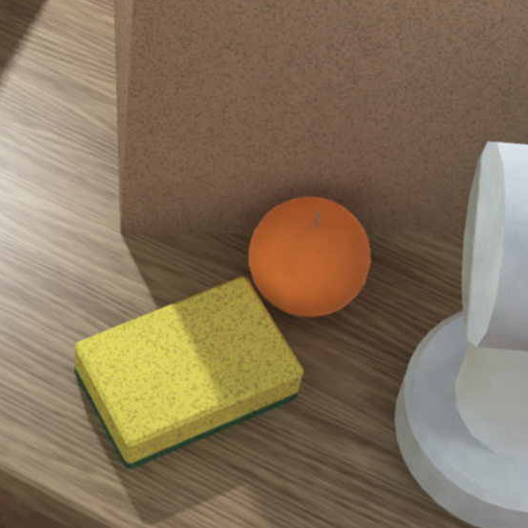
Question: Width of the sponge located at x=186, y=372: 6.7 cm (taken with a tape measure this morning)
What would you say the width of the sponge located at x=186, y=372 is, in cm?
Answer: 6.7 cm

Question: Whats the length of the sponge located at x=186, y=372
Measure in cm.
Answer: 10 cm

